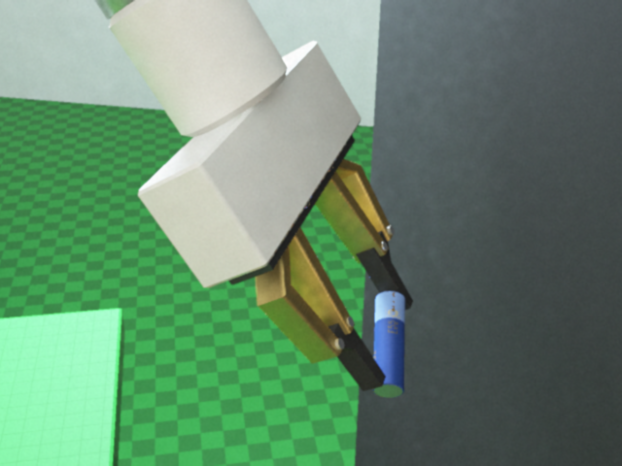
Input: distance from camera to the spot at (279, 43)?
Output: 290.7 cm.
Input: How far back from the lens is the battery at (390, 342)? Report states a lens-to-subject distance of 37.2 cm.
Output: I'll go with the given 37.2 cm.
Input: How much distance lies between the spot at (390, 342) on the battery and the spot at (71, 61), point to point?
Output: 296.1 cm
